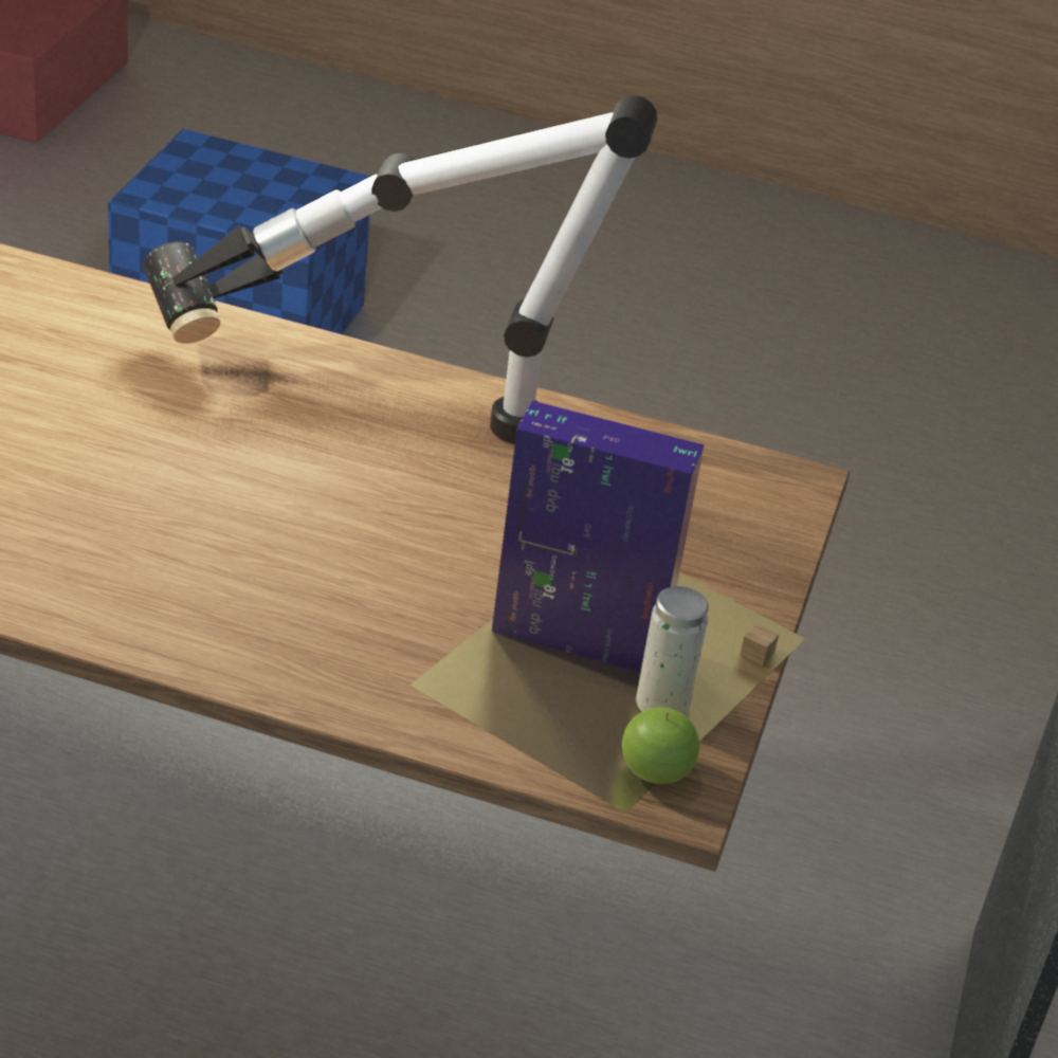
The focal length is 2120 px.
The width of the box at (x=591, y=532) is 0.2 m.
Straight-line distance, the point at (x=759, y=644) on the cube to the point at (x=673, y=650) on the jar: 0.18 m.
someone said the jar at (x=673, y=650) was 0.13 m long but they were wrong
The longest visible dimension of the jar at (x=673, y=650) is 0.14 m.
